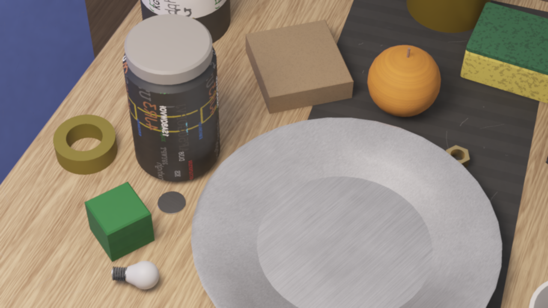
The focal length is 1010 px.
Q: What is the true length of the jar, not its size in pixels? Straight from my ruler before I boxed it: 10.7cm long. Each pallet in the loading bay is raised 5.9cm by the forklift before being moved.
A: According to the information above, 10.7cm.
